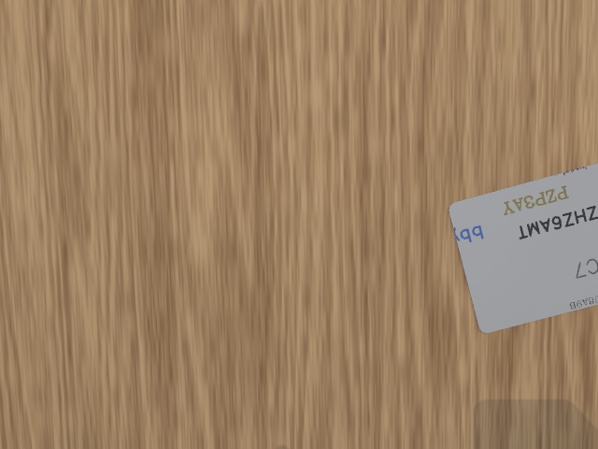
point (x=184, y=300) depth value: 21.1 cm
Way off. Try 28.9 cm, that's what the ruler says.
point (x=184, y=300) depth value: 28.9 cm
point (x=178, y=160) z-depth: 28.2 cm
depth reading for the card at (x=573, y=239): 26.4 cm
